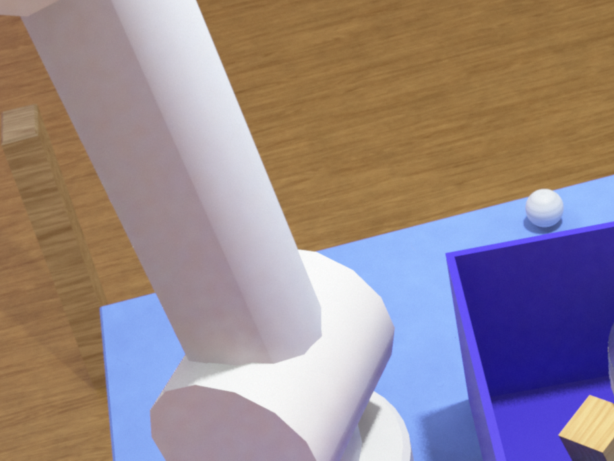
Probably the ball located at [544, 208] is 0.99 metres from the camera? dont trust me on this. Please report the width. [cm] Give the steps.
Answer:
Distance ≈ 98.1 cm
Edge pixels: (531, 194), (557, 221)
Size in pixels = √((557 − 531)² + (221 − 194)²) = 37 px
Focal length ≈ 1410 px
Physical size = distance × size in pixels / focal length = 98.1 × 37 / 1410 = 2.6 cm
